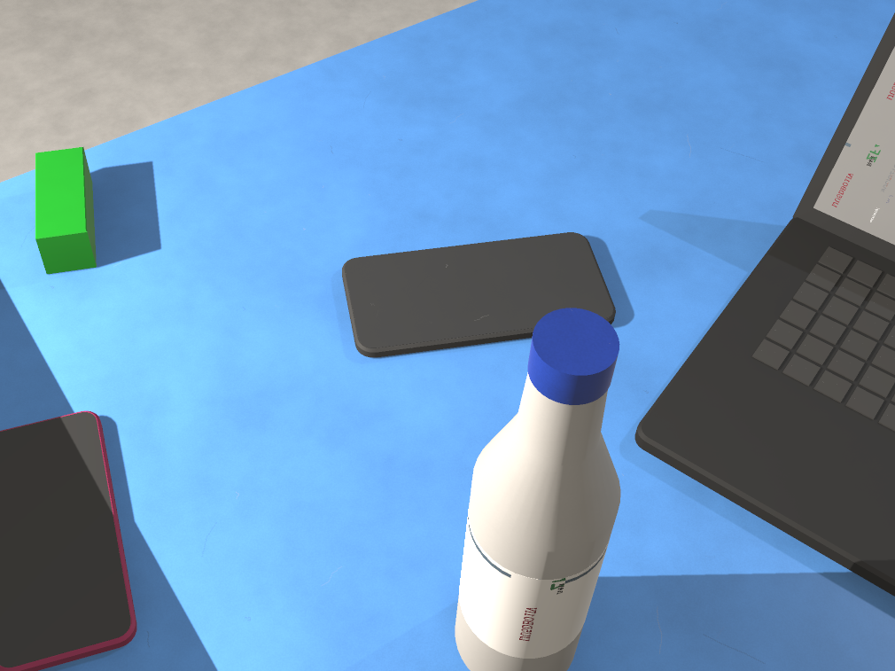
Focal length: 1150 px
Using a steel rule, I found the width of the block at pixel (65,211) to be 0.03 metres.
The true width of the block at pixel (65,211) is 0.03 metres.
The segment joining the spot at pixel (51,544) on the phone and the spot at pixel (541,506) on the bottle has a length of 0.242 metres.
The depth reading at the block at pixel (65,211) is 0.615 metres.
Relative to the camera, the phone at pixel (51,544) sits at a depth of 0.506 metres.
